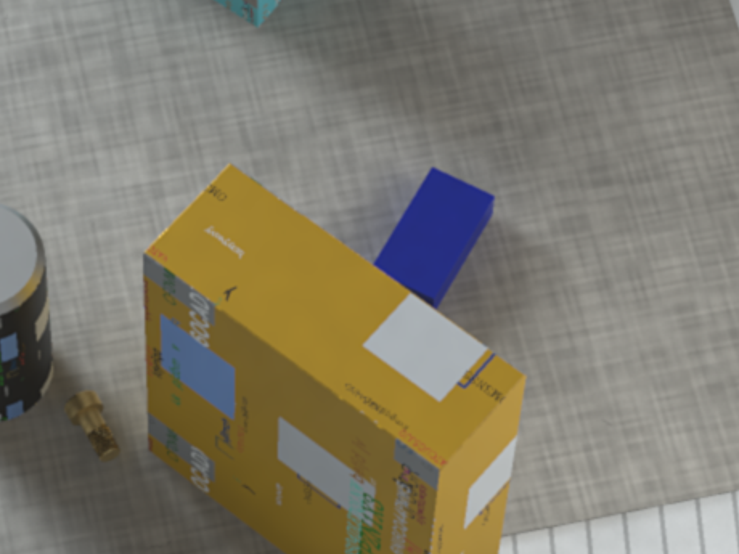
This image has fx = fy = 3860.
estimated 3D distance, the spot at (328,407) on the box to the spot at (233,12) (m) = 0.39
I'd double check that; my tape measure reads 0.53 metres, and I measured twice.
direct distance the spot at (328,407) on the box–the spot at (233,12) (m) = 0.53
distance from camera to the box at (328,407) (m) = 2.42
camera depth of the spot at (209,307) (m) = 2.43
